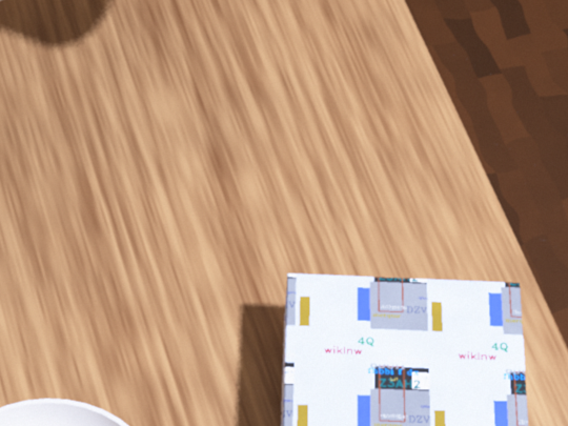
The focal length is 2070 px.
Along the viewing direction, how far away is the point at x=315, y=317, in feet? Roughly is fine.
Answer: 4 ft.
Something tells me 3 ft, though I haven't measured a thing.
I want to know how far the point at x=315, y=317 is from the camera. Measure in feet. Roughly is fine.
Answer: 4 ft.
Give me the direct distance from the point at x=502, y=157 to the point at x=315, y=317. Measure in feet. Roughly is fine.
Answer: 4 ft.
